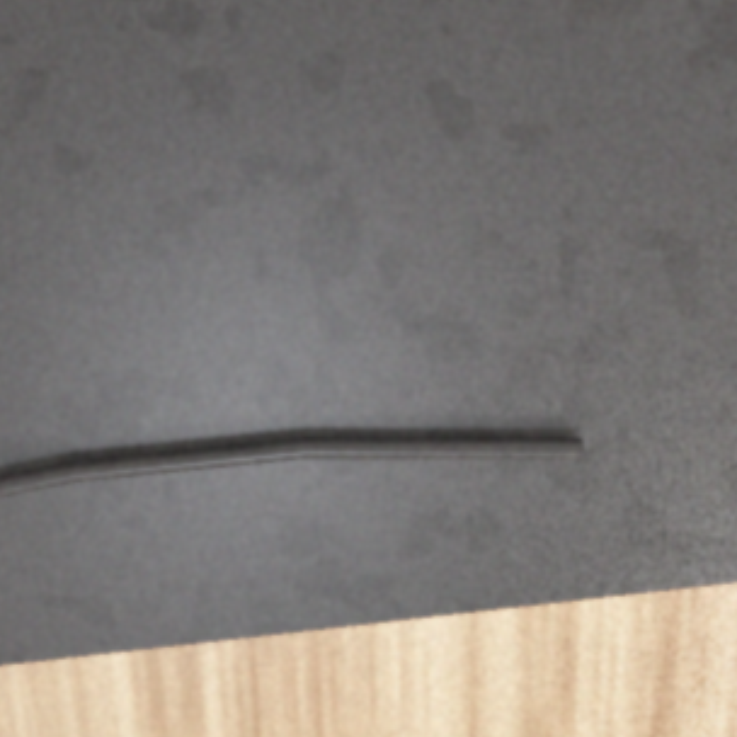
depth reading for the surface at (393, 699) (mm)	206
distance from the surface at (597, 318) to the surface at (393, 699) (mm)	83
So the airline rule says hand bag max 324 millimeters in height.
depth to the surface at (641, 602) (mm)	203
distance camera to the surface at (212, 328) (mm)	174
